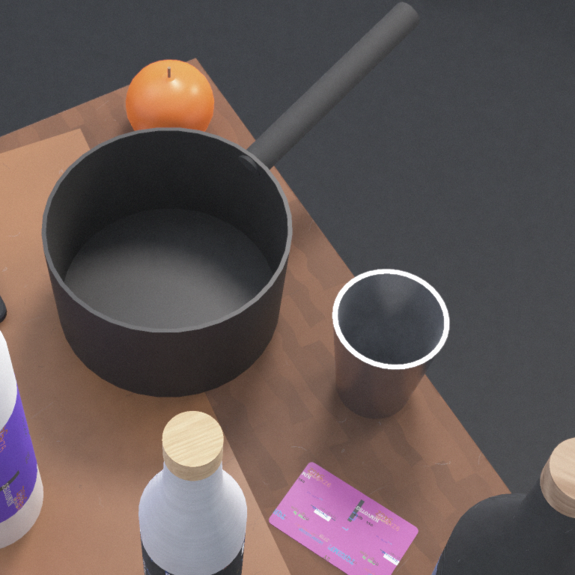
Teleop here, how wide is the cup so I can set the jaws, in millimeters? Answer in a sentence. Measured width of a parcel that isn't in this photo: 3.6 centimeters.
In reality, the cup is 71 mm wide.
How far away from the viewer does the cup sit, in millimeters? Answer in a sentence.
Along the camera's viewing axis, the cup is 874 mm out.
